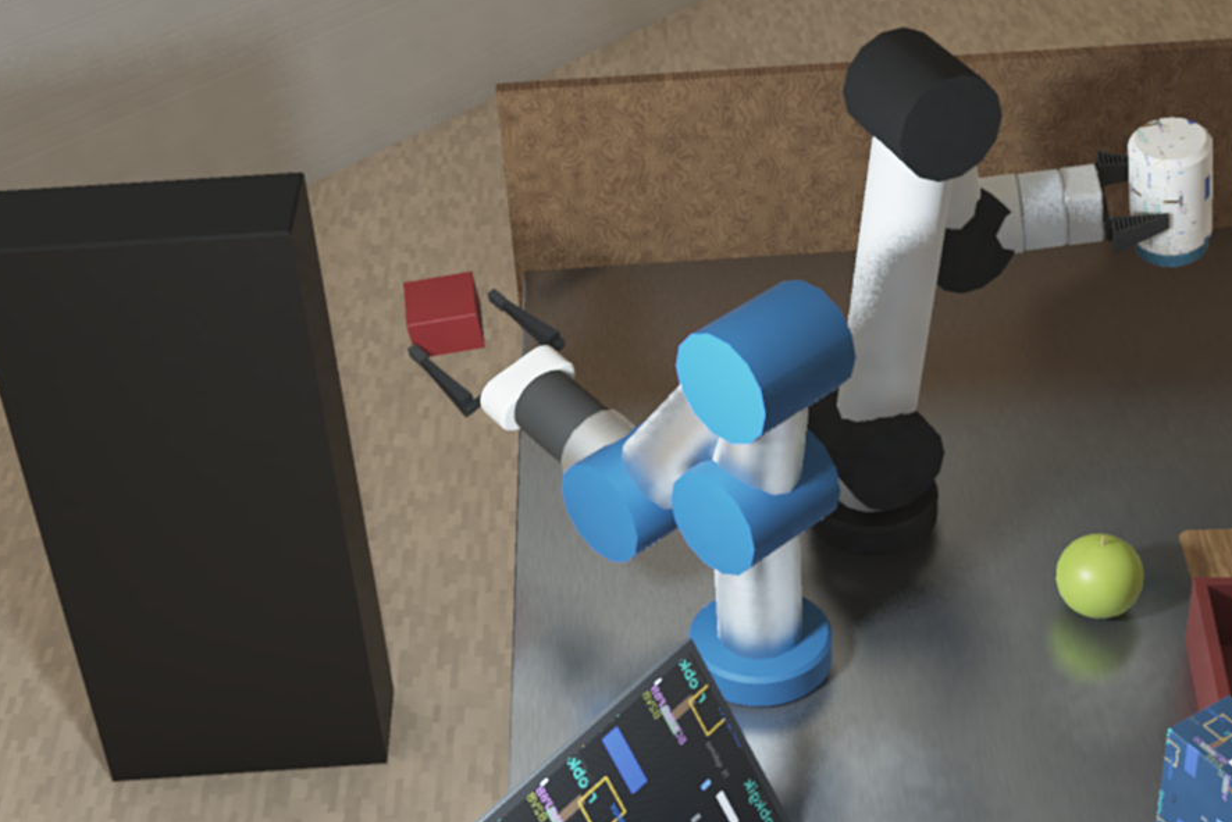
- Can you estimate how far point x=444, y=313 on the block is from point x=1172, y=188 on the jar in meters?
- approx. 0.7 m
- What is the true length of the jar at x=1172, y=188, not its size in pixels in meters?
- approx. 0.14 m
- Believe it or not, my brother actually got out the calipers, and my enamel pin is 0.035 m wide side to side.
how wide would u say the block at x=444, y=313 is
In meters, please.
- approx. 0.07 m
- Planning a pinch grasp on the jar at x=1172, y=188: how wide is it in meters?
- approx. 0.08 m
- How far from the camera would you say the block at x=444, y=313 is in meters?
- approx. 2 m
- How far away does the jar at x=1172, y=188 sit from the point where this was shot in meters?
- approx. 1.94 m
